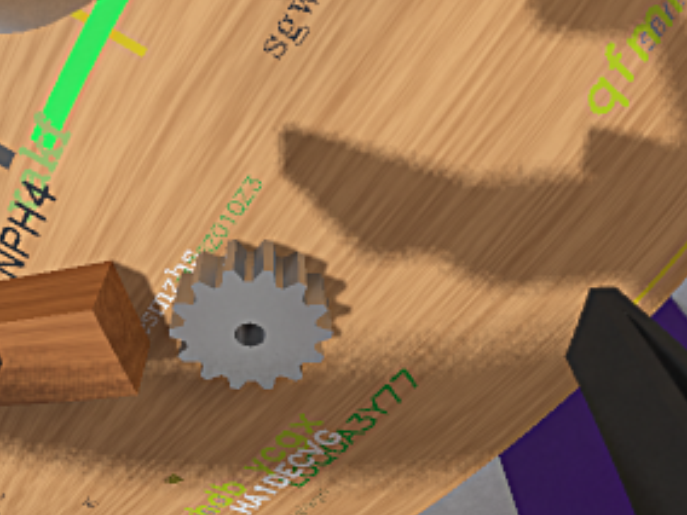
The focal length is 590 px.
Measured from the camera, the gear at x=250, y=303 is 187 mm away.
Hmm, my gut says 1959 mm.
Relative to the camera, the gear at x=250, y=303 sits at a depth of 187 mm.
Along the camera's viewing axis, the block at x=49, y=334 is 175 mm out.
